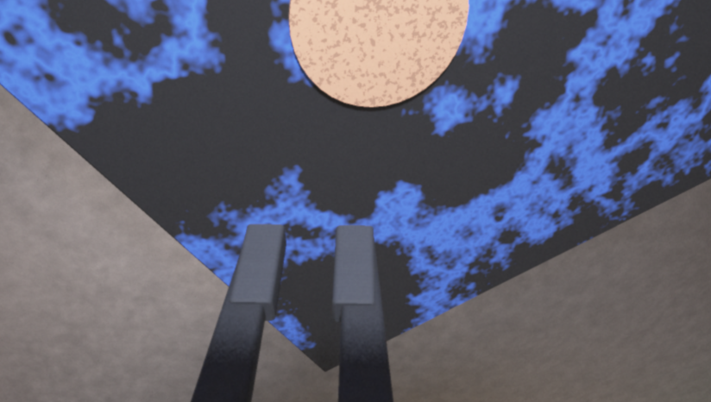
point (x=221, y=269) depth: 32.1 cm
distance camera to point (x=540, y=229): 36.6 cm
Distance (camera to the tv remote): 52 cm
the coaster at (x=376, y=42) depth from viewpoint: 24.6 cm
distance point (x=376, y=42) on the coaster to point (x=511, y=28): 7.8 cm
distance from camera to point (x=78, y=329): 130.7 cm
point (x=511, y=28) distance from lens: 26.1 cm
